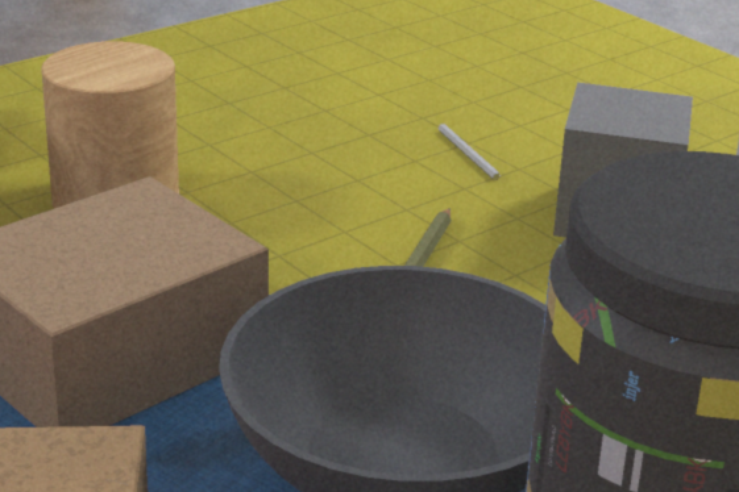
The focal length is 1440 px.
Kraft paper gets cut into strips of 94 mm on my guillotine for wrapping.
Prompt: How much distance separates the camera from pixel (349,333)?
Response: 522 mm.

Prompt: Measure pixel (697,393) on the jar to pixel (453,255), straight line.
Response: 299 mm.

